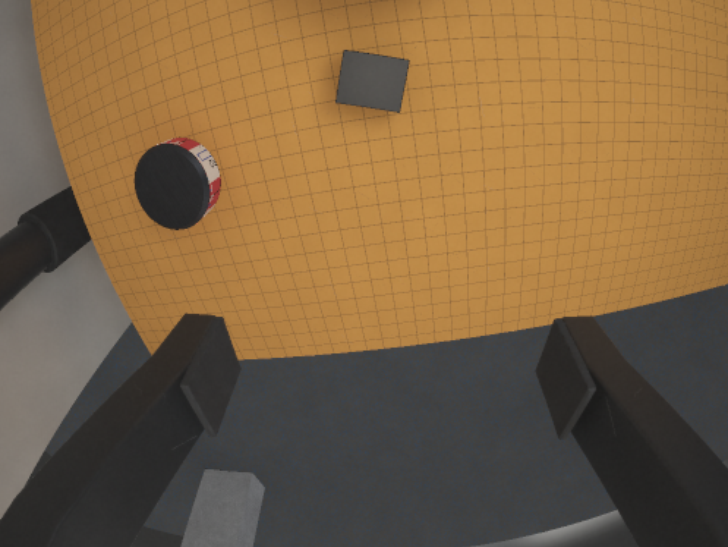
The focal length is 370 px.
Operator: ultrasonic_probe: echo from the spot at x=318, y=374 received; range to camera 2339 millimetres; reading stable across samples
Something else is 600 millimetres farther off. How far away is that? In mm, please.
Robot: Going by the figure you gave, it's 2939 millimetres.
